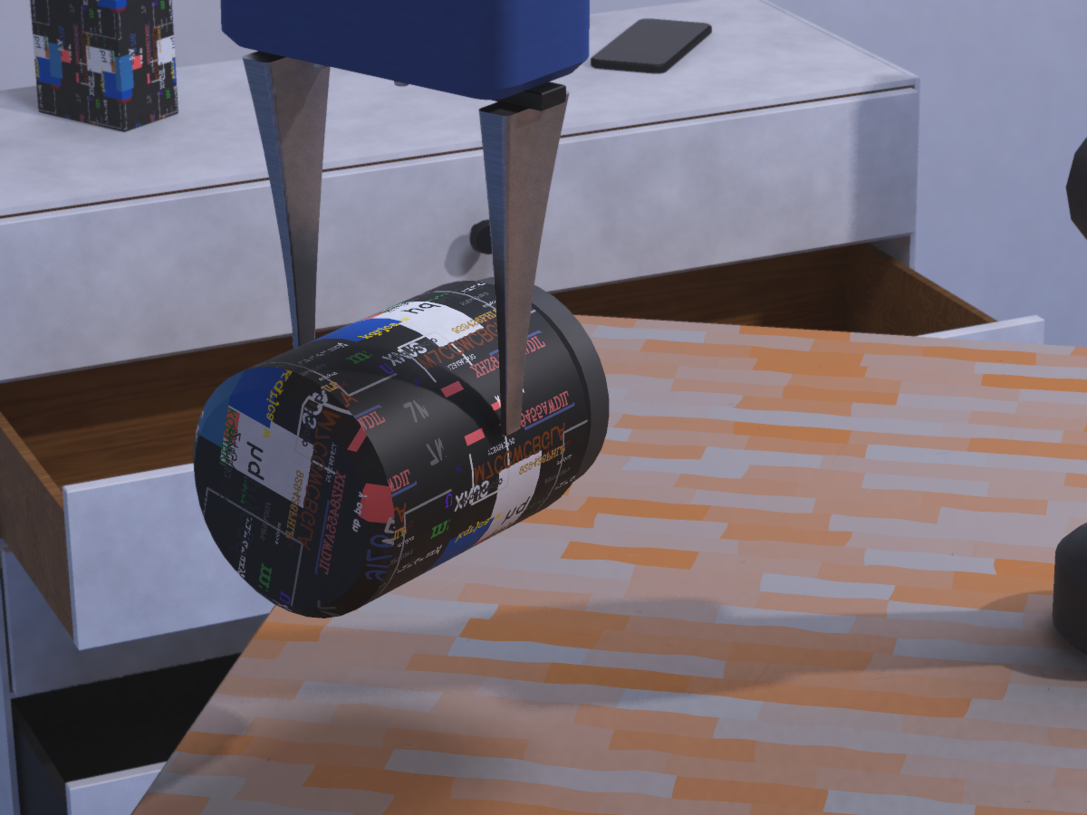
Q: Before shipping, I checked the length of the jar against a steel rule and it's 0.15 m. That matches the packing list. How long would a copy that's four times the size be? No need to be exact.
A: 0.6 m
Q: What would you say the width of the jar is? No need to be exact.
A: 0.08 m
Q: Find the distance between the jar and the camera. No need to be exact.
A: 1.04 m
